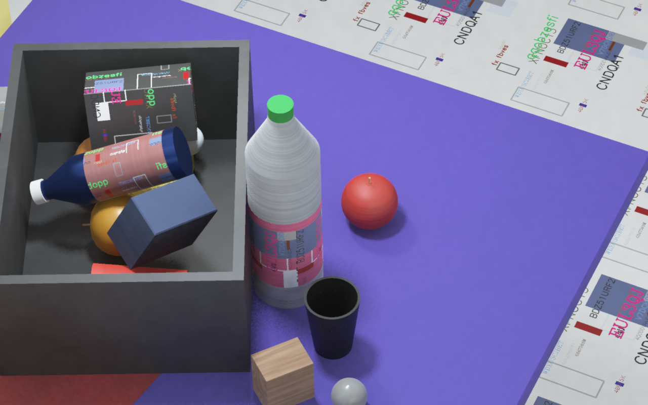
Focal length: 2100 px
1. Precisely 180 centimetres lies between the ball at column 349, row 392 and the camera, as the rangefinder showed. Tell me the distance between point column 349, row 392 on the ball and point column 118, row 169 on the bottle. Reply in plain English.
I get 29 centimetres.
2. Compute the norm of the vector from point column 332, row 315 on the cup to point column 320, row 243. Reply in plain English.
7 centimetres
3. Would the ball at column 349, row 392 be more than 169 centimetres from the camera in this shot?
yep
